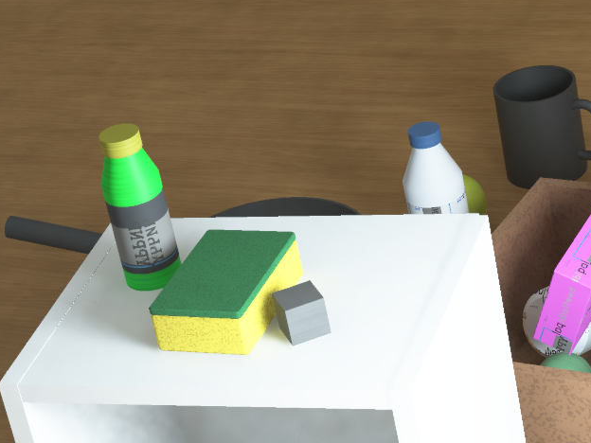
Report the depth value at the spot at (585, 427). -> 183 centimeters
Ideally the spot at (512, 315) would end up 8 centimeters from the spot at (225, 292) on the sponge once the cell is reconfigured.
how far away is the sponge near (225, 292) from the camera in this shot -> 160 centimeters
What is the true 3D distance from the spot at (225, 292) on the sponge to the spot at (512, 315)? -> 52 centimeters
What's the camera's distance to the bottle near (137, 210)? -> 167 centimeters
